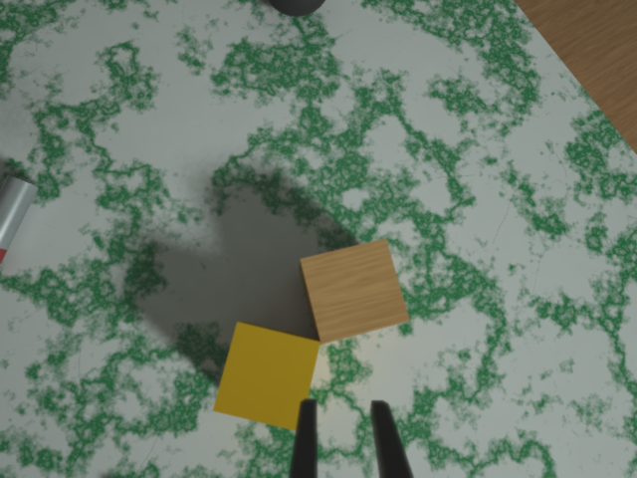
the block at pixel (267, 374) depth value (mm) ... 173
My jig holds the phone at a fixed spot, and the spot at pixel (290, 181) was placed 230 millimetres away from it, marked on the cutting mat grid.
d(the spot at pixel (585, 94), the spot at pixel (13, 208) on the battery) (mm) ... 334
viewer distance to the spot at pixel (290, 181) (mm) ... 230
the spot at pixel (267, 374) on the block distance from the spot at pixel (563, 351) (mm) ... 163
